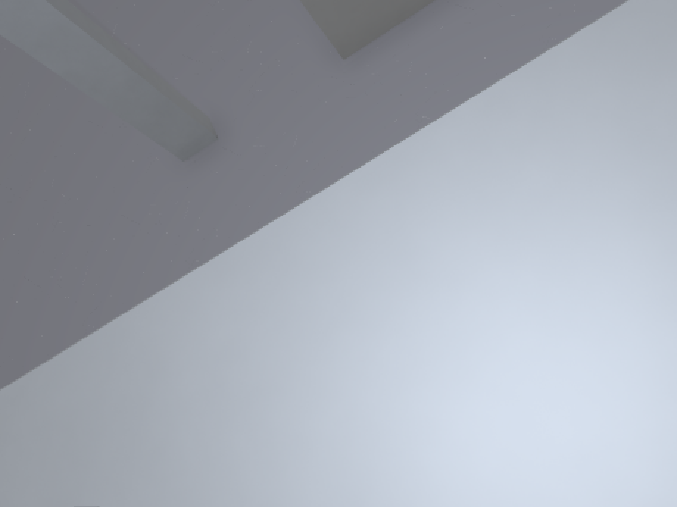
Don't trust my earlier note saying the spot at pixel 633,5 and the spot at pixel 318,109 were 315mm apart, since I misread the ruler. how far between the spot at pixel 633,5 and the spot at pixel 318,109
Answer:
The 3D distance between the spot at pixel 633,5 and the spot at pixel 318,109 comes to 1242mm.
